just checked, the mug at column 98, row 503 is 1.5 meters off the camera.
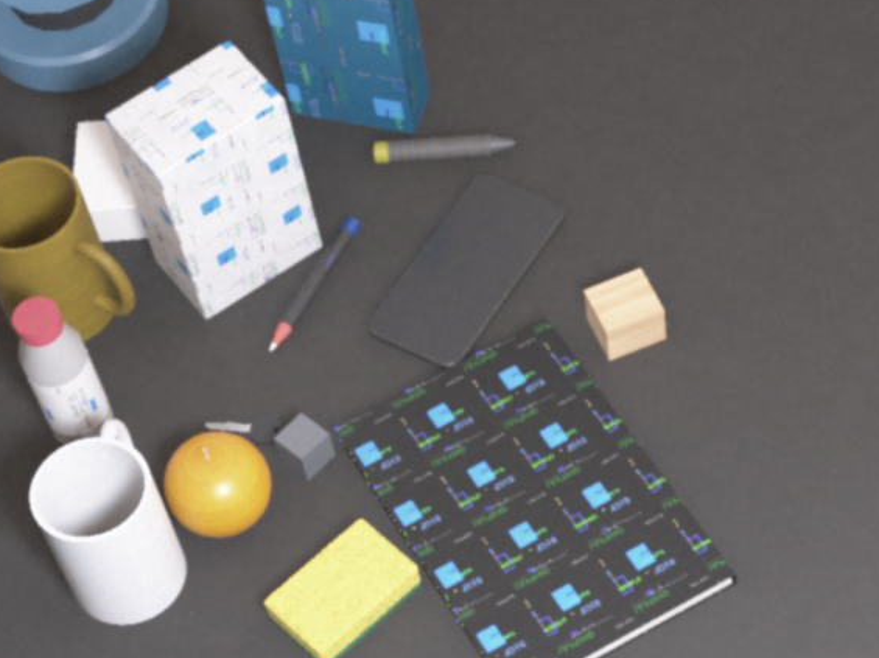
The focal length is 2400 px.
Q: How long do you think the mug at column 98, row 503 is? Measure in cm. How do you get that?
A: Distance = 150.0 cm, as given
Edge pixels: (68, 445), (153, 615)
Span in the image = √((153 − 68)² + (615 − 445)²) = 190 px
Real span = distance × span in the image / focal length = 150.0 × 190 / 2400 = 11.9 cm
